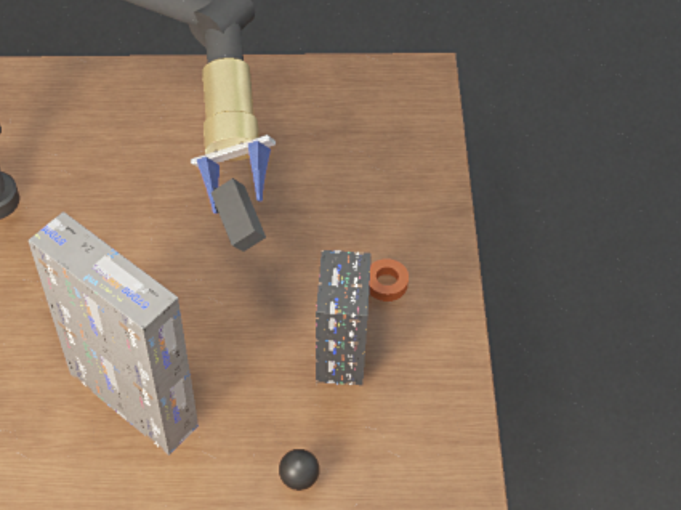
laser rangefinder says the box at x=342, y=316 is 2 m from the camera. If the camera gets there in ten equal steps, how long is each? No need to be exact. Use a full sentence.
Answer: It works out to 0.2 m.
